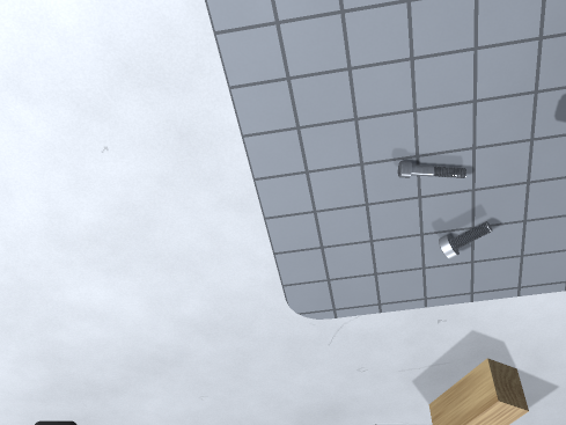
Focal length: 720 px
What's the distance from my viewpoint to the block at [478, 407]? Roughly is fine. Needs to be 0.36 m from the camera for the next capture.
I'd say 0.35 m.
